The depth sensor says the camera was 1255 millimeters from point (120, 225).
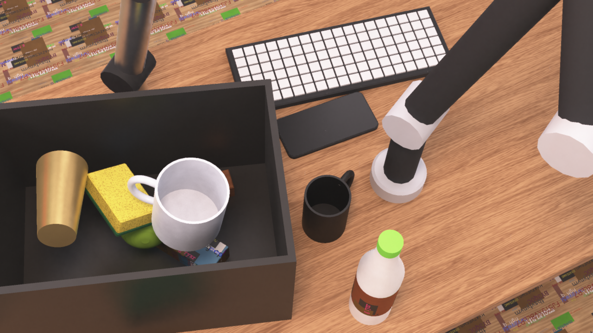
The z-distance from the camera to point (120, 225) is 1255 millimeters.
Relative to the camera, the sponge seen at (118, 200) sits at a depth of 1276 millimeters.
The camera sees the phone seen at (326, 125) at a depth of 1555 millimeters.
